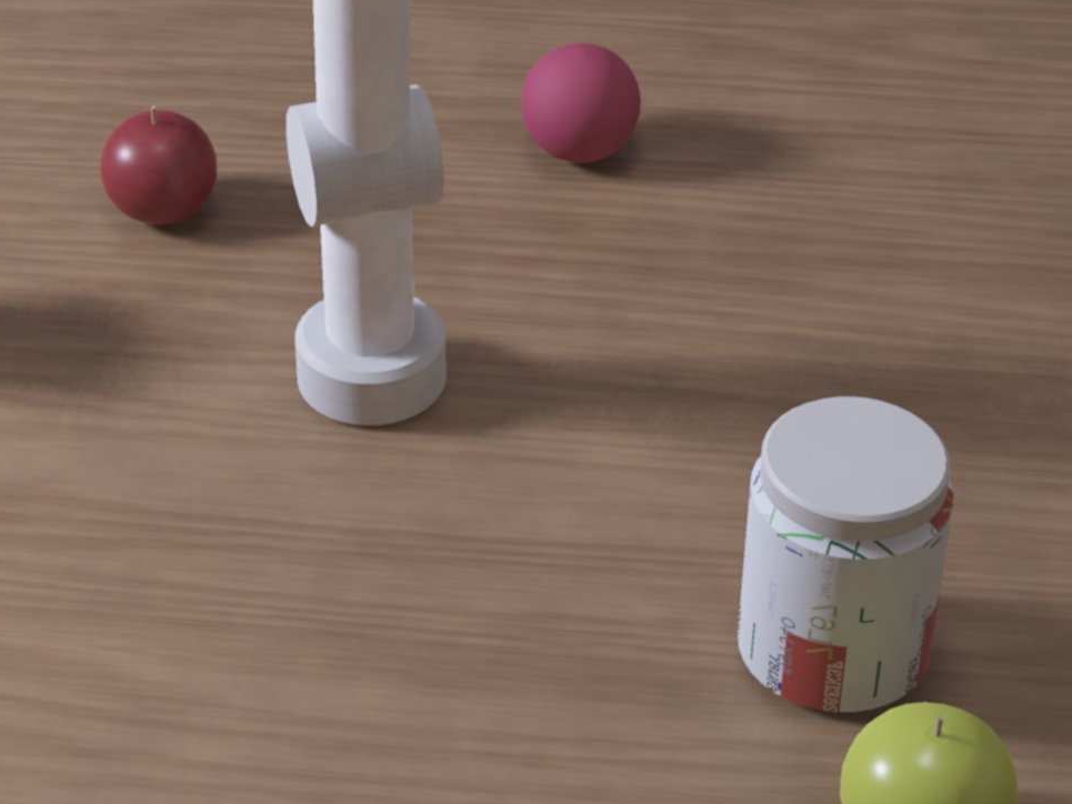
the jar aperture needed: 3.3 in.
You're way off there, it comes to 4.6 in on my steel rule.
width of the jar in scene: 4.6 in.
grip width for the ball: 3.6 in.
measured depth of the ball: 81.2 in.
